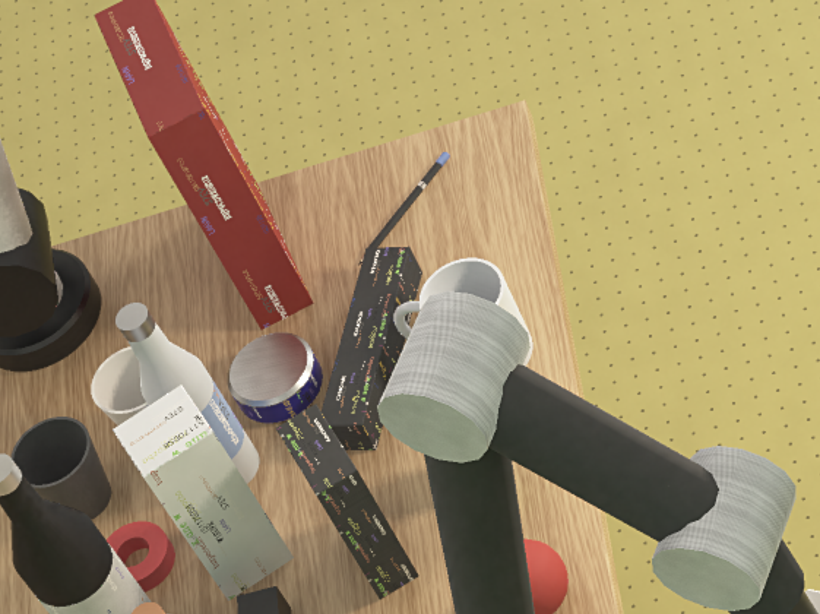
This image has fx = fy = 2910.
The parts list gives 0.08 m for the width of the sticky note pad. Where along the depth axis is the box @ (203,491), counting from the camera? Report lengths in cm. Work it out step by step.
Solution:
Actual size ≈ 6.9 cm
Edge pixels: (170, 515), (237, 470)
Size in the image = √((237 - 170)² + (515 - 470)²) = 81 px
Depth = focal length · actual size / size in the image = 2910 · 6.9 / 81 = 247.9 cm
